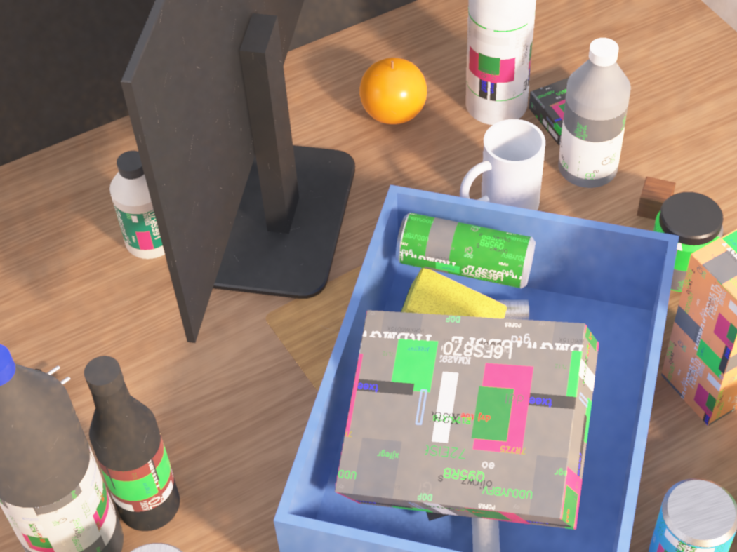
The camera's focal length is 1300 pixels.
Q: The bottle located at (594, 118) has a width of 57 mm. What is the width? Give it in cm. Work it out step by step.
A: Actual size = 5.7 cm (as stated)
No estimate is needed, so the answer is 5.7 cm.
